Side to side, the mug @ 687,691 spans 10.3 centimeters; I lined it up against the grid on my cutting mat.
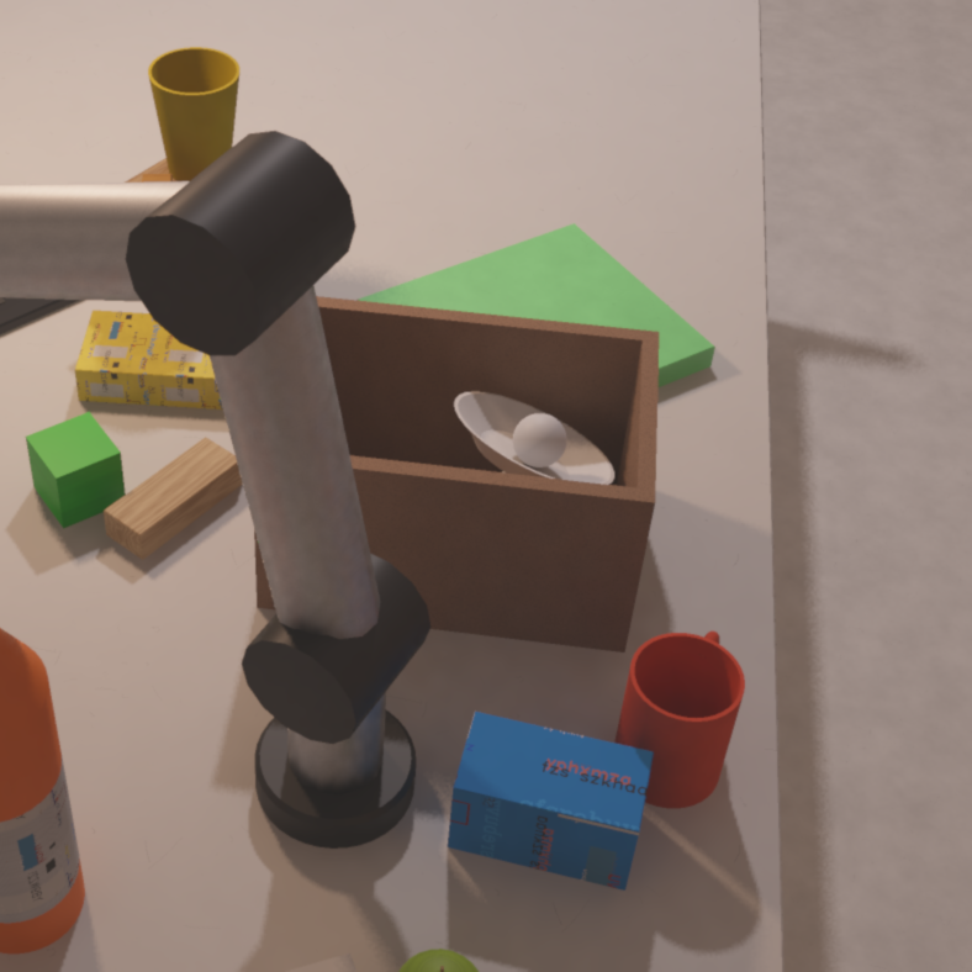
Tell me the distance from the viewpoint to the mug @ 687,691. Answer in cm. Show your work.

True span = 10.3 cm (given)
Opposite edges: (622, 705), (733, 729)
Apparent span = sqrt((733 - 622)**2 + (729 - 705)**2) = 114 px
Focal length ~ 1670 px
Distance from the camera = focal length * true span / apparent span = 1670 * 10.3 / 114 = 150.9 cm
